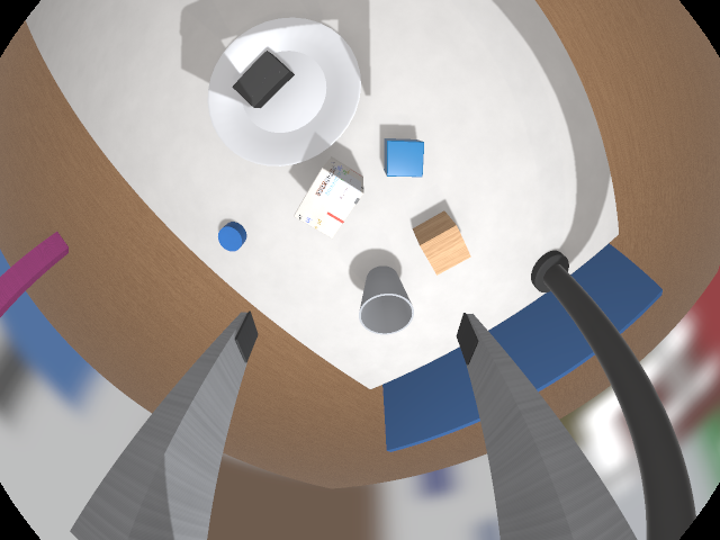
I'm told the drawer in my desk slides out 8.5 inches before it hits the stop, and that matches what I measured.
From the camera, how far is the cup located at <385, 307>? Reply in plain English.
16.8 inches.
